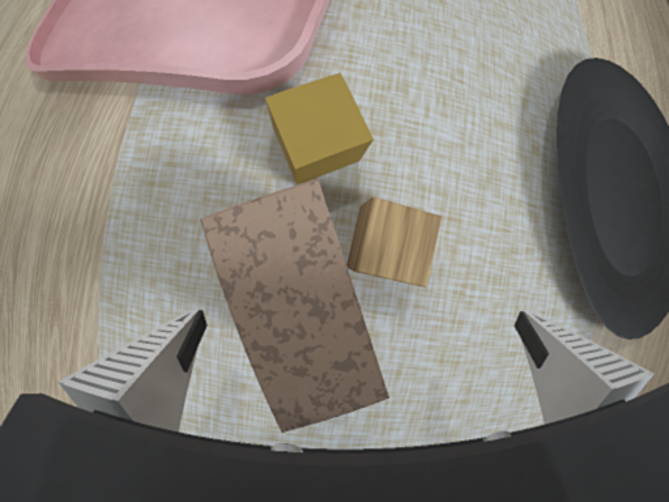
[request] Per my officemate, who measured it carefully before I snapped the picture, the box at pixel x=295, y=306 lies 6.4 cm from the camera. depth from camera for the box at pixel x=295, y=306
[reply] 6.4 cm.
